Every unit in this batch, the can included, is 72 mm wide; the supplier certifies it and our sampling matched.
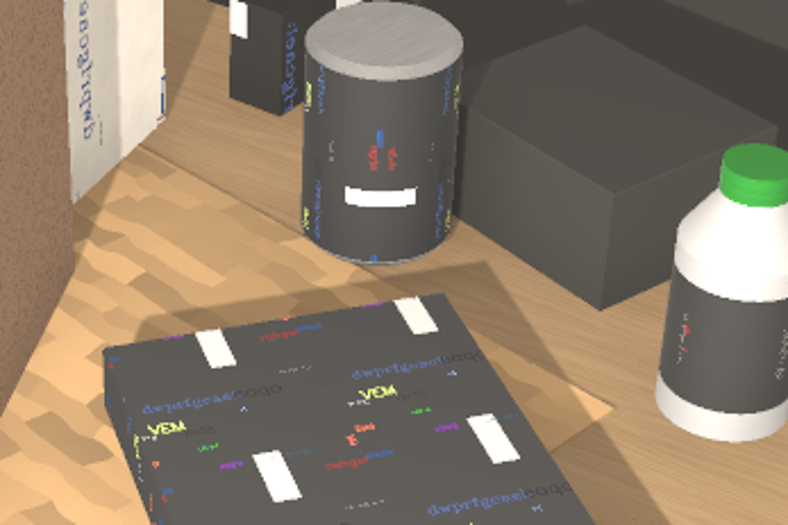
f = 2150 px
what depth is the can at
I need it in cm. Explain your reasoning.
Physical size = 7.2 cm (as stated)
Opposite edges: (303, 131), (455, 135)
Size in pixels = √((455 − 303)² + (135 − 131)²) = 152 px
Depth = focal length × physical size ÷ size in pixels = 2150 × 7.2 ÷ 152 = 101.8 cm
